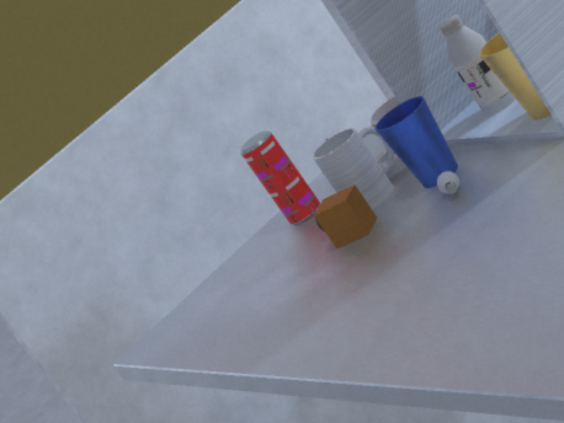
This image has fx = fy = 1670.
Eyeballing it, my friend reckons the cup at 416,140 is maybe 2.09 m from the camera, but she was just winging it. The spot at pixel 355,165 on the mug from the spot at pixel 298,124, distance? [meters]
0.58 m
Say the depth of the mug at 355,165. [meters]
2.22 m
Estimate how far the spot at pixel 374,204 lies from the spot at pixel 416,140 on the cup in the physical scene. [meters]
0.14 m
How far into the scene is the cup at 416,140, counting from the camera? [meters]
2.14 m
